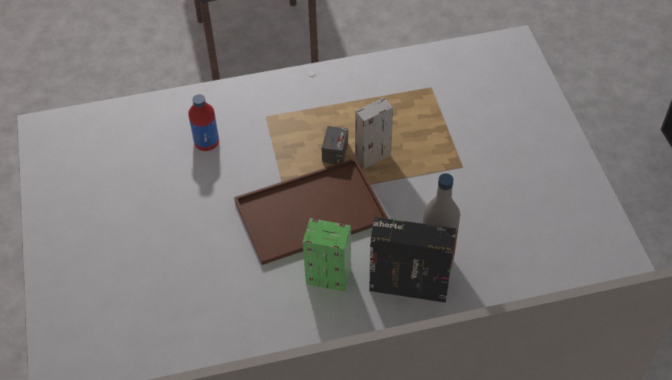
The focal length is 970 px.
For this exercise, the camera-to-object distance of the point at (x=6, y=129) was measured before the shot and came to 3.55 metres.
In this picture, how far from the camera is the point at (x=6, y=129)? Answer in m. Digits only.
3.55

